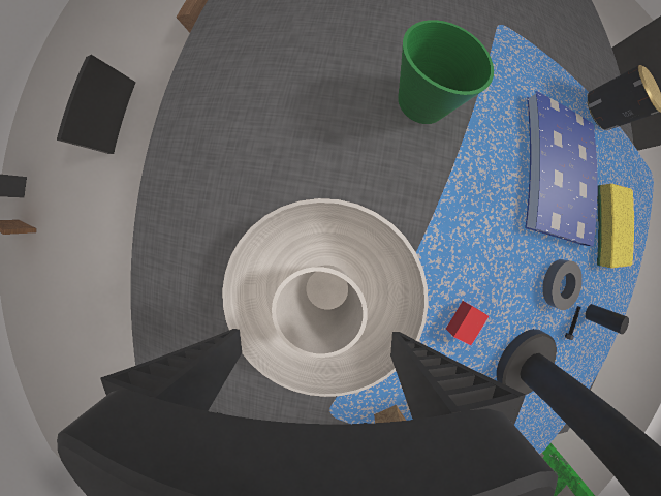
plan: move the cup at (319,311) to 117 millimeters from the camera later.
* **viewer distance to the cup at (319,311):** 247 millimeters.
